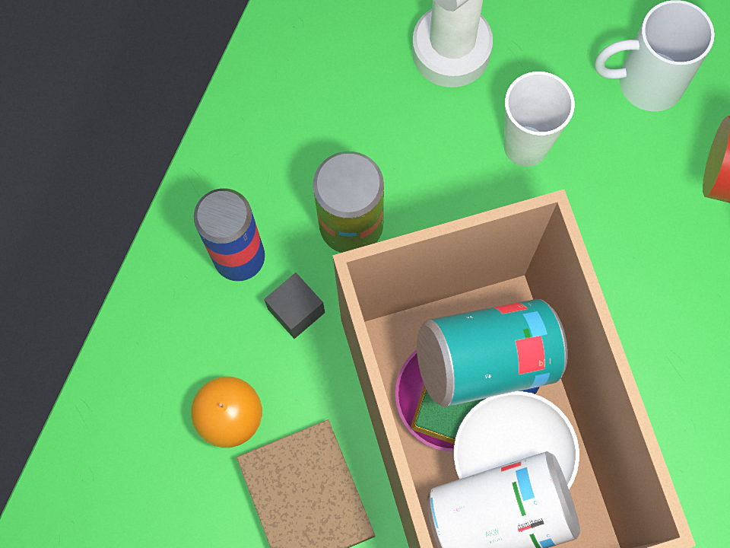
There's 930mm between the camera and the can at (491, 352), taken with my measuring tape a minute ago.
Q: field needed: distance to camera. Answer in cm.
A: 93
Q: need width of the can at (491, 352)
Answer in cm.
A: 7.3
